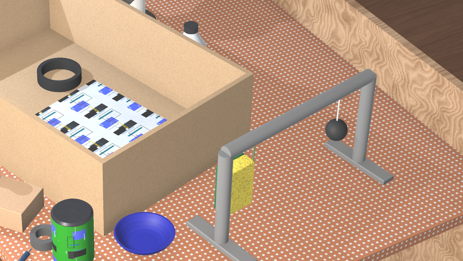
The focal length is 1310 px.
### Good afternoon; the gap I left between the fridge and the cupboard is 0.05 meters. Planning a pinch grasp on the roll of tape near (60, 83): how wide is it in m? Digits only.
0.09

